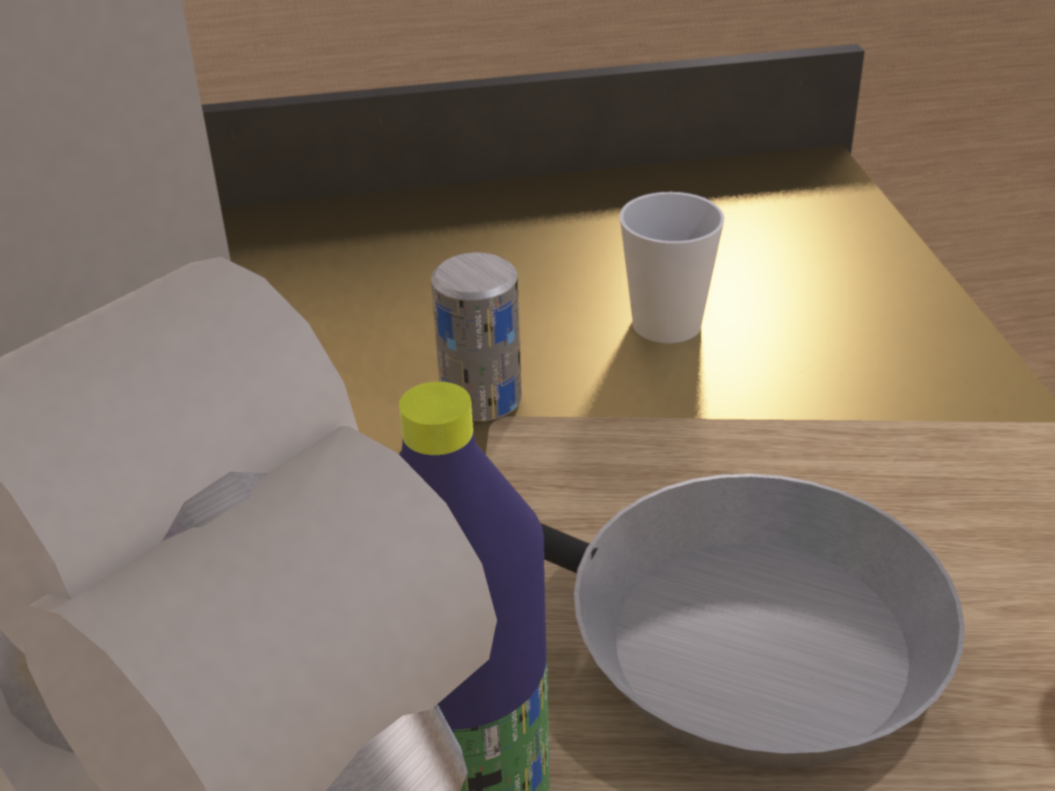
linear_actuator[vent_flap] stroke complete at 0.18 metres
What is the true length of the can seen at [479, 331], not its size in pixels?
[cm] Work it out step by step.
Depth ≈ 101.9 cm
Endpoints: (473, 253), (480, 421)
Size in the image = √((480 - 473)² + (421 - 253)²) = 168 px
Focal length ≈ 1300 px
Real size = depth · size in the image / focal length = 101.9 · 168 / 1300 = 13.2 cm
